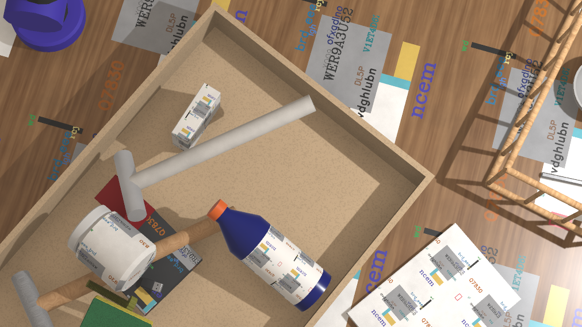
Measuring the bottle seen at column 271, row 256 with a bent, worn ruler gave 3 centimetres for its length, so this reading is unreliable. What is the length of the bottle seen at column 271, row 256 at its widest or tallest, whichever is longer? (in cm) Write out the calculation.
Distance from the camera ≈ 152.7 cm
Endpoints: (212, 206), (319, 296)
Apparent span = sqrt((319 - 212)^2 + (296 - 206)^2) = 140 px
Focal length ≈ 1120 px
Real span = distance from the camera * apparent span / focal length = 152.7 * 140 / 1120 = 19.1 cm
